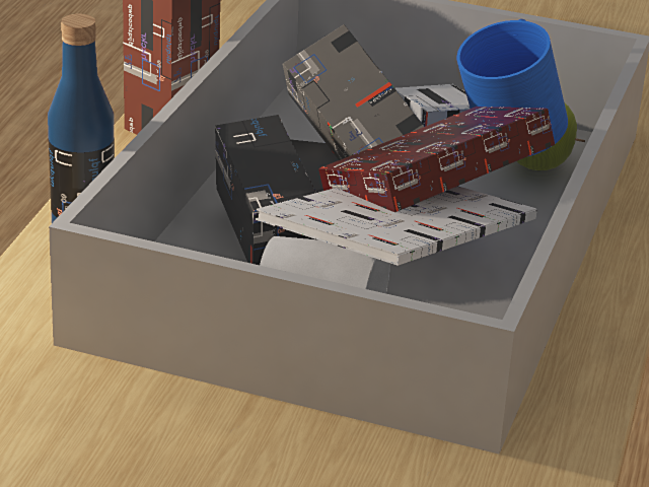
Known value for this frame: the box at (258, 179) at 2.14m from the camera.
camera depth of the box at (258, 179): 2.14m
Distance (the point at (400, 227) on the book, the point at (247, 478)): 0.33m
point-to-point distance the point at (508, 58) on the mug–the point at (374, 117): 0.22m
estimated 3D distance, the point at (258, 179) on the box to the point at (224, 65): 0.25m
